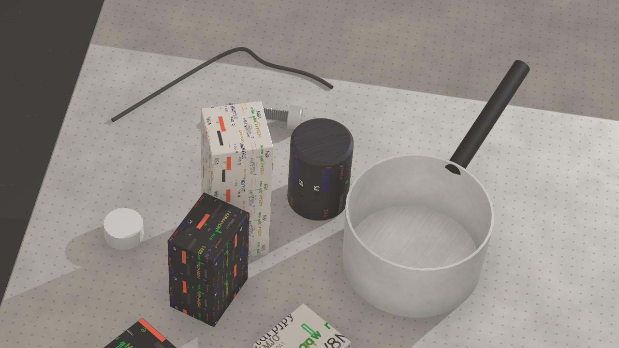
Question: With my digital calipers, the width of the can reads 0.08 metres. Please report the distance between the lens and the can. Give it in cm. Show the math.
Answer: Physical size = 8.0 cm (from the question)
Opposite edges: (288, 166), (350, 172)
Size in the image = √((350 - 288)² + (172 - 166)²) = 62 px
Focal length ≈ 1630 px
Distance = focal length × physical size / size in the image = 1630 × 8.0 / 62 = 210.3 cm
